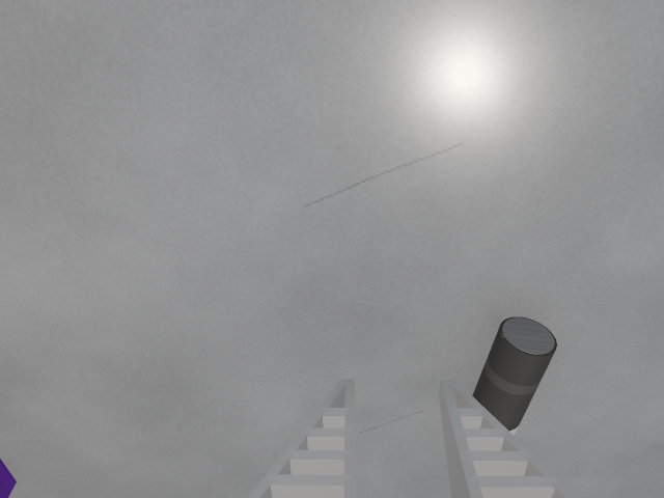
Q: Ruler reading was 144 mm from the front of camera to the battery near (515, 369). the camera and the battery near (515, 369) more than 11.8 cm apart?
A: Yes.
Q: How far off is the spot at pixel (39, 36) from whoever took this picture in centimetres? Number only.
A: 11.2
